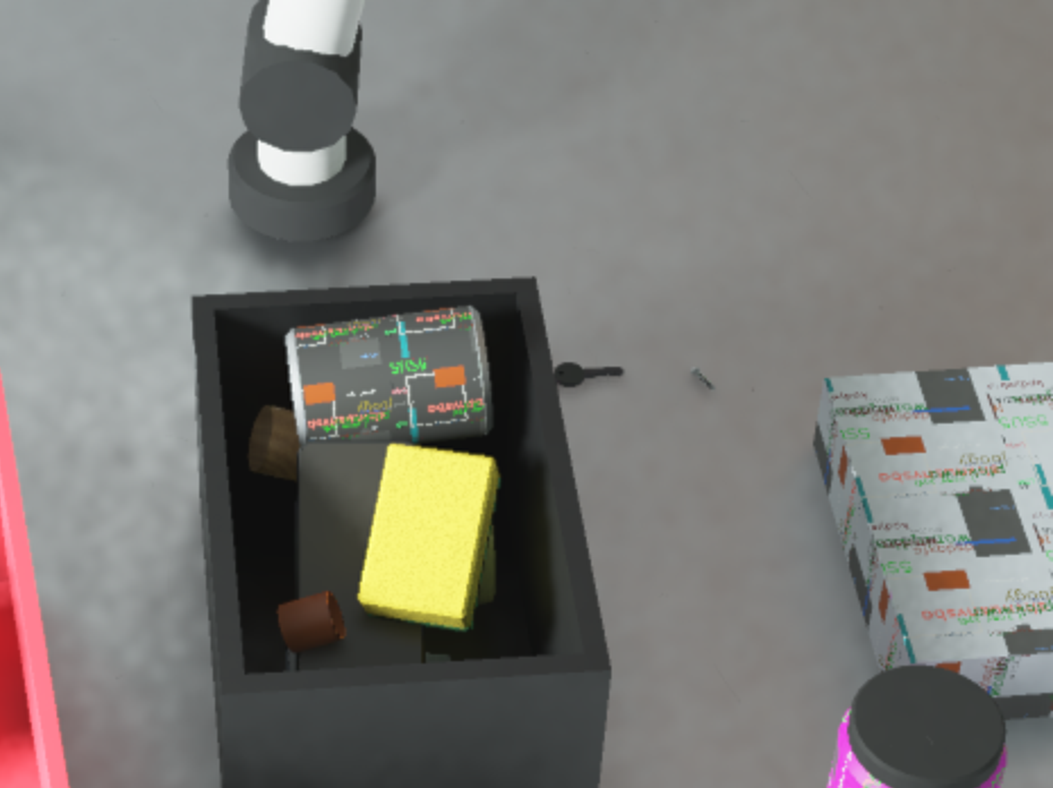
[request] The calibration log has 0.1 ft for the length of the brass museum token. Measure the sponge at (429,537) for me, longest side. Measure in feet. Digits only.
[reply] 0.3
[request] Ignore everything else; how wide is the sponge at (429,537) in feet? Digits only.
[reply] 0.2
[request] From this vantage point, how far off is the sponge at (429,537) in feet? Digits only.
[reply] 5.3
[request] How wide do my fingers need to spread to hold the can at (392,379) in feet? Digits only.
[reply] 0.2
